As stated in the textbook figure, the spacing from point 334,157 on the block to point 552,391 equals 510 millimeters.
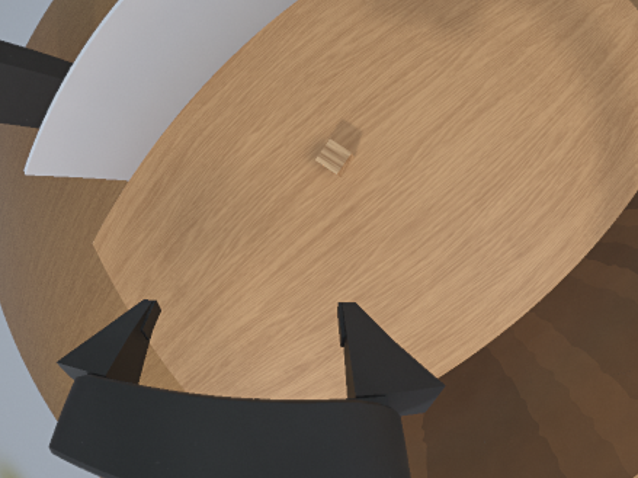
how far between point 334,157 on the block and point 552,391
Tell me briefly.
Based on your figure, 510 millimeters.
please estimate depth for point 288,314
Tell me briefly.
Depth: 426 millimeters.
